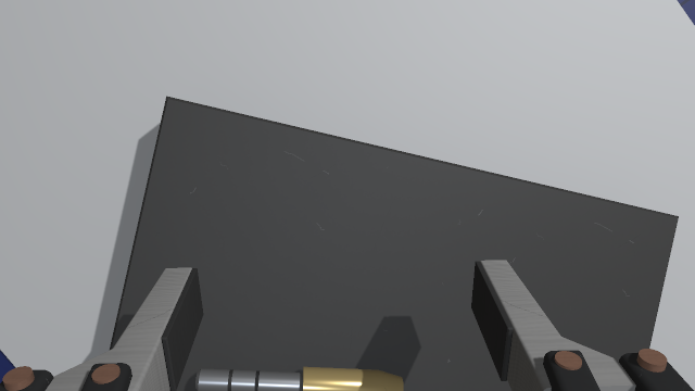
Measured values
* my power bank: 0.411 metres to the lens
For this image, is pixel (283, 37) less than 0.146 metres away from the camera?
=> No.
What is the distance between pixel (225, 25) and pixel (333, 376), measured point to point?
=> 0.116 metres.
